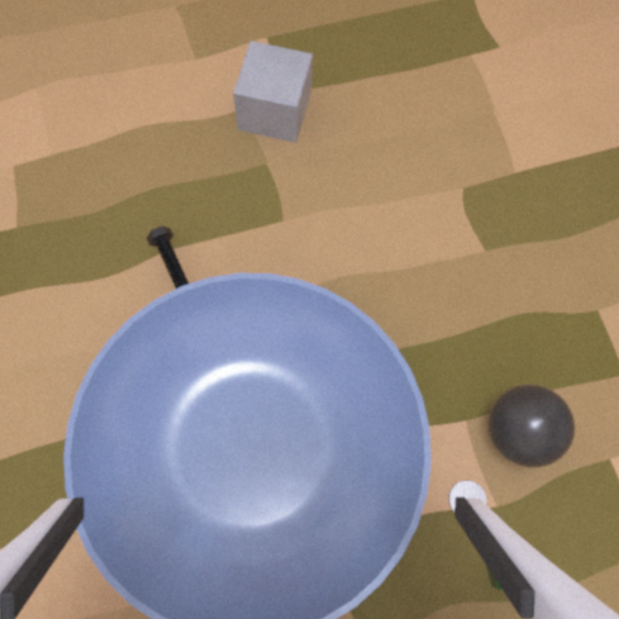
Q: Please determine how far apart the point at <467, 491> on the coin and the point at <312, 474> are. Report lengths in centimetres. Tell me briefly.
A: Around 7.7 cm.
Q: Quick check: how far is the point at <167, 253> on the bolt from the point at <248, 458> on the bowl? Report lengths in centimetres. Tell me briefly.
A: 11.7 cm or so.
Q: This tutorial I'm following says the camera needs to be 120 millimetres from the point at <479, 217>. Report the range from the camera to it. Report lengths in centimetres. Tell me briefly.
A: About 38.9 cm.
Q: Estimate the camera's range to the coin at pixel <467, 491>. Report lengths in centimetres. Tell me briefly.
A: Close to 33.8 cm.
